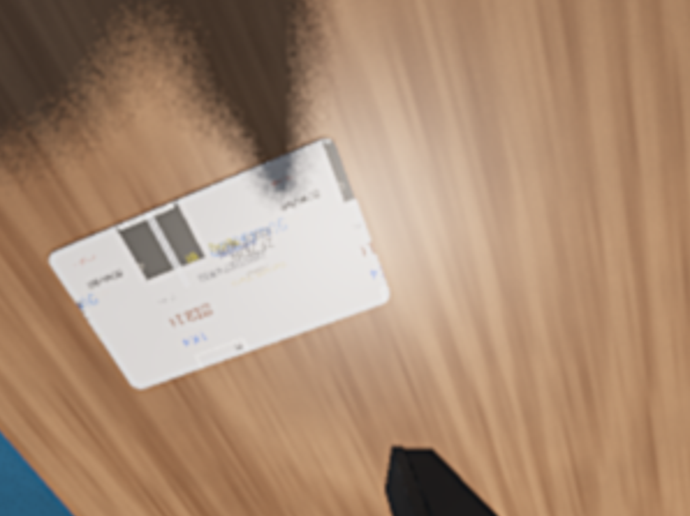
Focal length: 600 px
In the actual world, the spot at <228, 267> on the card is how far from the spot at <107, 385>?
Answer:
about 59 mm
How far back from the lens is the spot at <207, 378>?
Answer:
about 185 mm
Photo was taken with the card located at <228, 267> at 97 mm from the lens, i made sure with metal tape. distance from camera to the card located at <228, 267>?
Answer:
97 mm
